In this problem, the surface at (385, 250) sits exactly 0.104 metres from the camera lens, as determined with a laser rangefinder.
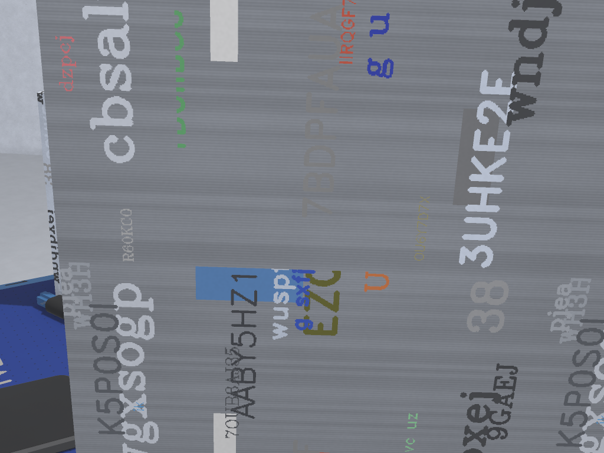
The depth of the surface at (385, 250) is 0.104 metres.
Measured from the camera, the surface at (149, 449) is 0.116 metres away.
